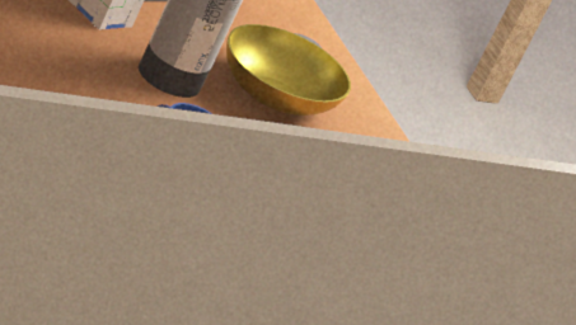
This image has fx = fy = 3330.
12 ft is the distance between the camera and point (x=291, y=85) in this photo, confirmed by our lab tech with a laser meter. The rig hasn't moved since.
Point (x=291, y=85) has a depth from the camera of 12 ft.
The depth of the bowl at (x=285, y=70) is 12 ft.
